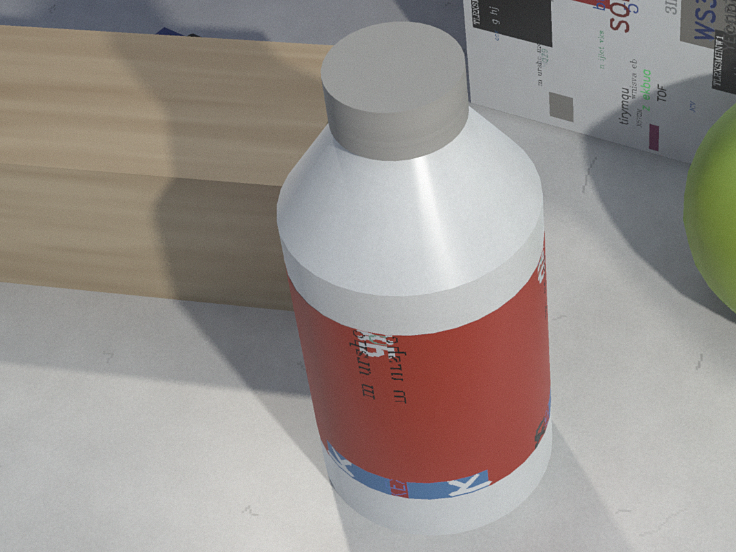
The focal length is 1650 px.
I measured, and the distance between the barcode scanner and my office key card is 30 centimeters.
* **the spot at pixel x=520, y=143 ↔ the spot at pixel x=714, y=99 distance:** 6 centimeters.
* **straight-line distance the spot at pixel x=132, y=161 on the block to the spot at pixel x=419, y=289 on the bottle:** 13 centimeters.
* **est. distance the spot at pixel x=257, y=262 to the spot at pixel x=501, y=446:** 10 centimeters.
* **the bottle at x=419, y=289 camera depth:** 35 centimeters.
